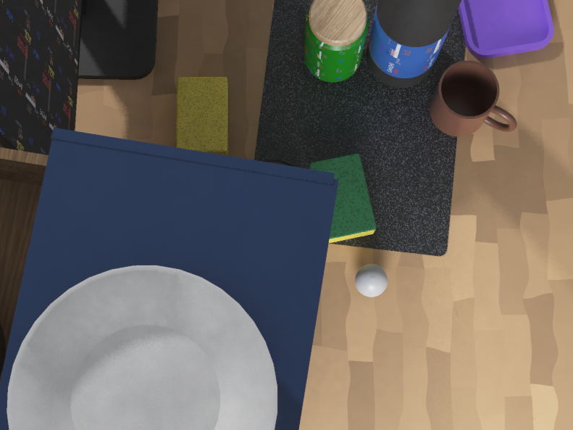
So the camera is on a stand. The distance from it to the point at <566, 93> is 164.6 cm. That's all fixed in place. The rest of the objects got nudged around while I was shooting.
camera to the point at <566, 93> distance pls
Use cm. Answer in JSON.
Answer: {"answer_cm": 164.6}
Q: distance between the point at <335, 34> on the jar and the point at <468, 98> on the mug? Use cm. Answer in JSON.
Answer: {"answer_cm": 27}
